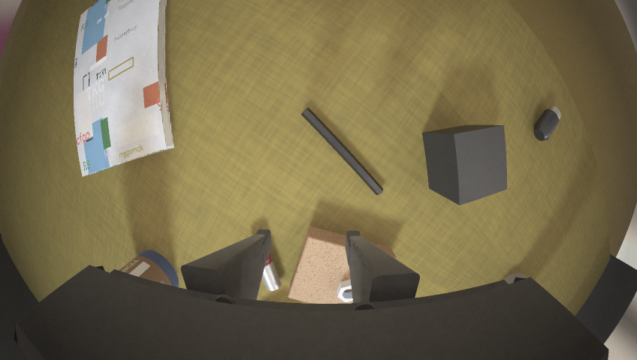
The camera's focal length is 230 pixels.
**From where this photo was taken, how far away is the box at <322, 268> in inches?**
6.7

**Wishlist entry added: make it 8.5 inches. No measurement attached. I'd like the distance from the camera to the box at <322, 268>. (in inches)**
6.7

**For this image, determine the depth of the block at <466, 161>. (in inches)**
5

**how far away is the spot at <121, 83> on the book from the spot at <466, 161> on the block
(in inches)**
11.2

